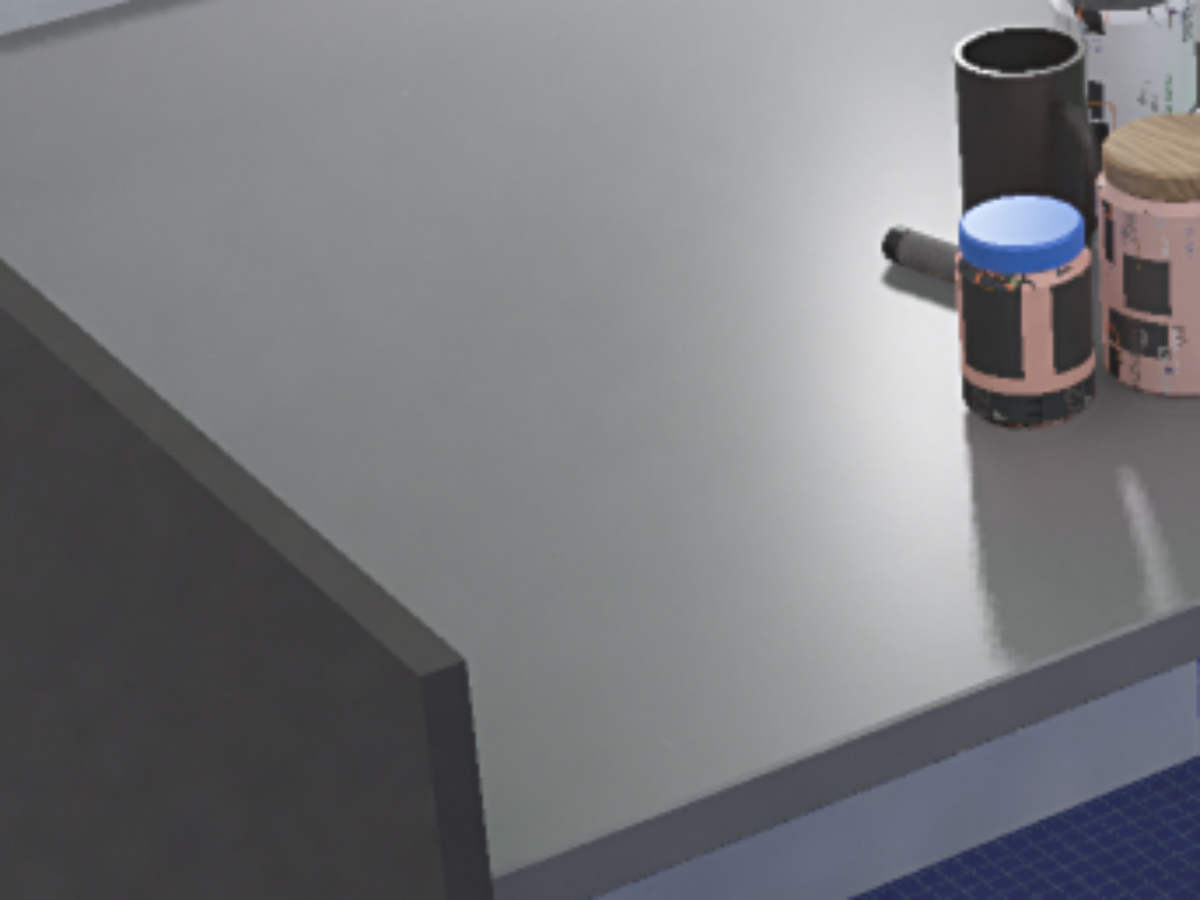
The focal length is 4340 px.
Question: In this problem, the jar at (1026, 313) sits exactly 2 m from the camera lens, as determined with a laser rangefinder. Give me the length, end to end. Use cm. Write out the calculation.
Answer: Depth = 200.0 cm (given)
Edge pixels: (1019, 197), (1031, 428)
Span in pixels = √((1031 - 1019)² + (428 - 197)²) = 231 px
Physical span = depth · span in pixels / focal length = 200.0 · 231 / 4340 = 10.6 cm
